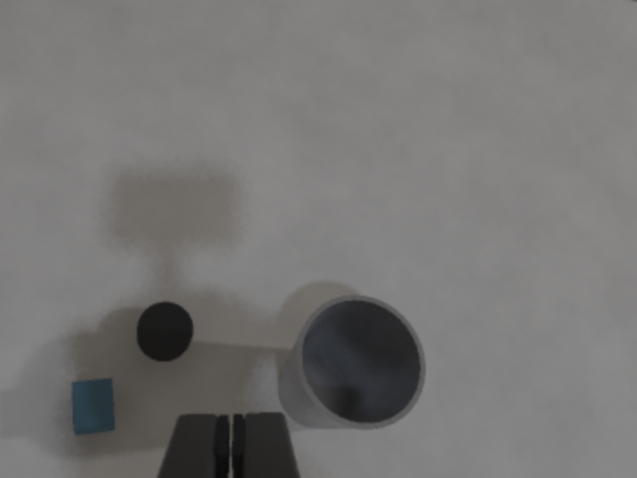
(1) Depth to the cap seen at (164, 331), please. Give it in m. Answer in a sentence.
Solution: The scene depth at the cap seen at (164, 331) is 0.412 meters.
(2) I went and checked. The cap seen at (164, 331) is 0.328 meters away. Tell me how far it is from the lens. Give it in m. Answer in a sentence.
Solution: The distance between the lens and the cap seen at (164, 331) is 0.328 meters.
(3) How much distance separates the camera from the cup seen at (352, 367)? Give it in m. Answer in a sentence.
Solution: The z-distance from the camera to the cup seen at (352, 367) is 0.347 meters.
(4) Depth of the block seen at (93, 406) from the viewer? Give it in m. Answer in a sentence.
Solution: Along the camera's viewing axis, the block seen at (93, 406) is 0.298 meters out.
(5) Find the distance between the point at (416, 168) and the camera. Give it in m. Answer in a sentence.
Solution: Along the camera's viewing axis, the point at (416, 168) is 0.421 meters out.
